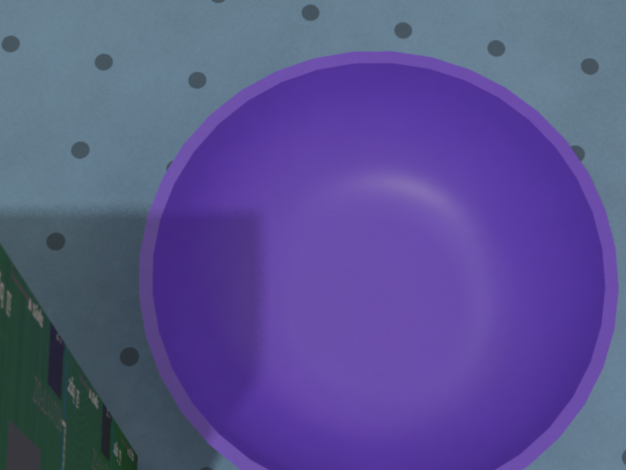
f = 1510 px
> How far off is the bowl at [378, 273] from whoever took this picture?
363mm
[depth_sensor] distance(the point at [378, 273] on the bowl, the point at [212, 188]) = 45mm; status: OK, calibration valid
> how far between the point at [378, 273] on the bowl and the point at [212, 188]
45mm
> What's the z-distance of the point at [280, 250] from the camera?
363mm
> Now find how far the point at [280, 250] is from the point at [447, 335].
45mm
